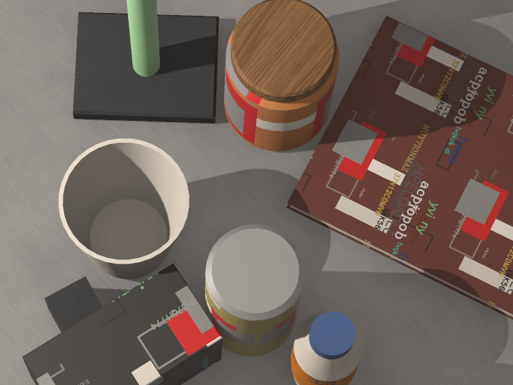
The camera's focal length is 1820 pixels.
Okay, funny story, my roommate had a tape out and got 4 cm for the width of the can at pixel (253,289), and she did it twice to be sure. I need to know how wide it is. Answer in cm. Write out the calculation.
Physical size = 4.0 cm (from the question)
There's nothing to calculate: the width is 4.0 cm.
